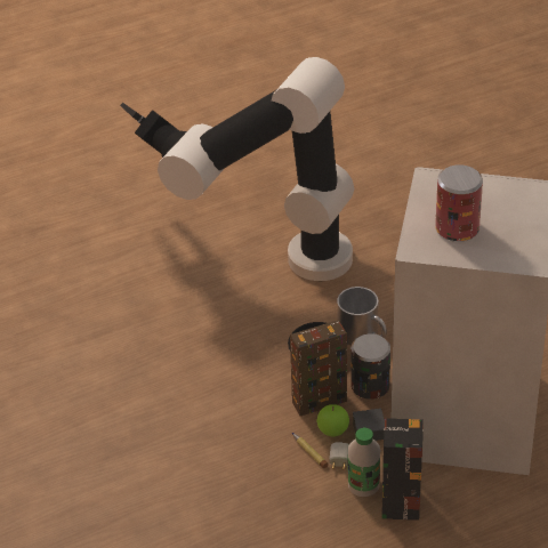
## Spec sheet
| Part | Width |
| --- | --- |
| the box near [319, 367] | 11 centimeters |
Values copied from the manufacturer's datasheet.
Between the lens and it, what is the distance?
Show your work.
Physical size ≈ 11.0 cm (your figure)
Edges: (292, 369), (346, 367)
Size in pixels = √((346 - 292)² + (369 - 367)²) = 54 px
Focal length ≈ 1630 px
Distance = focal length × physical size / size in pixels = 1630 × 11.0 / 54 = 332.0 cm
